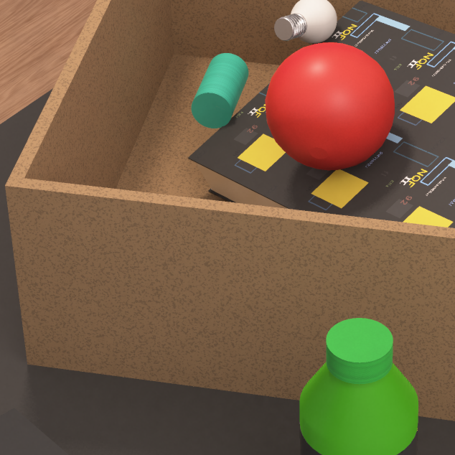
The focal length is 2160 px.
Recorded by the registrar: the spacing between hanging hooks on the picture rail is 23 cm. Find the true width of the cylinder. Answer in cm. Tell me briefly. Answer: 2.3 cm
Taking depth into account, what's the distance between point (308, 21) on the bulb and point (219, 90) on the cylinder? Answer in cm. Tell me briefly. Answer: roughly 6.4 cm
